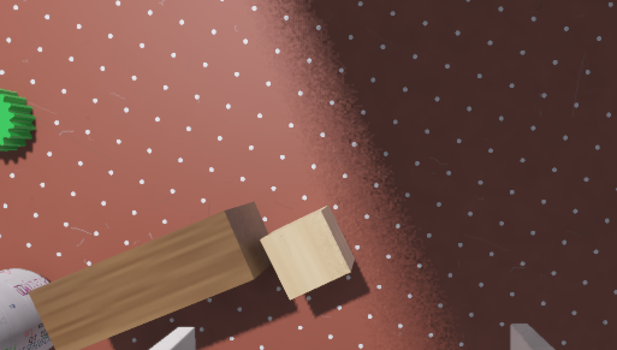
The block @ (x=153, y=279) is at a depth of 238 mm.
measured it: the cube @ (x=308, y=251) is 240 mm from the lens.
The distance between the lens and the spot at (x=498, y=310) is 258 mm.
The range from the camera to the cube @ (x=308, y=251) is 240 mm.
